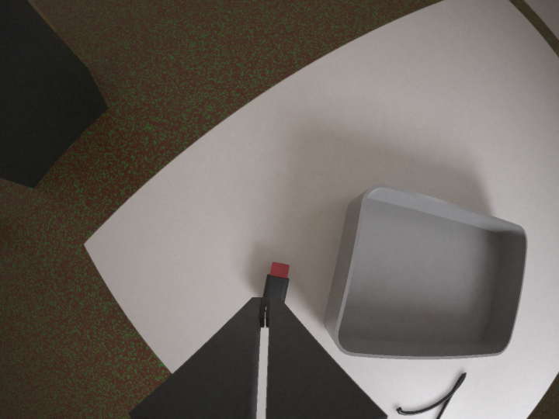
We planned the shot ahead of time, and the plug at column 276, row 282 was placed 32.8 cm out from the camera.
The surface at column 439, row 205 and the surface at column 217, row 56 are 173.8 cm apart.
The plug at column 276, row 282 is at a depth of 32.8 cm.
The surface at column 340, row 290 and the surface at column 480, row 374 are 38 cm apart.
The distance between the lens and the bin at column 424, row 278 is 34.9 cm.
